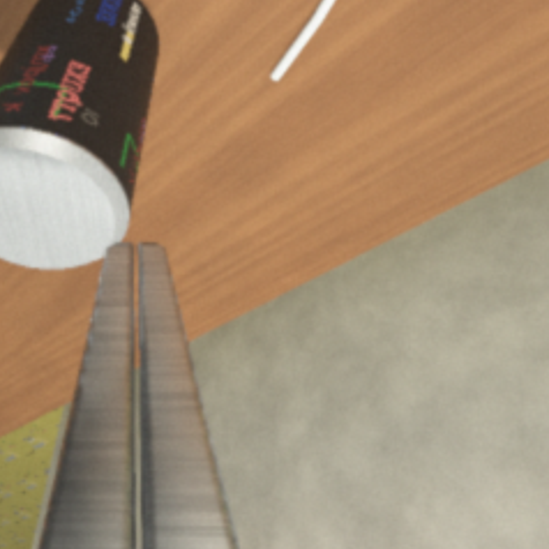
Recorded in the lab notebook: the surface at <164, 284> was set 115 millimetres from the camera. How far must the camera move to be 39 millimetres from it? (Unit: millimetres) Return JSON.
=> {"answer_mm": 76}
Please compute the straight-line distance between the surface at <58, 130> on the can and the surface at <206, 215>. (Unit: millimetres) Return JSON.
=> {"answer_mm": 199}
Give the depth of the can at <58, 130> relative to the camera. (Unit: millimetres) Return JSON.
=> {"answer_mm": 141}
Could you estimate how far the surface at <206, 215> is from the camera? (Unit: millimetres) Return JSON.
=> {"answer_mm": 339}
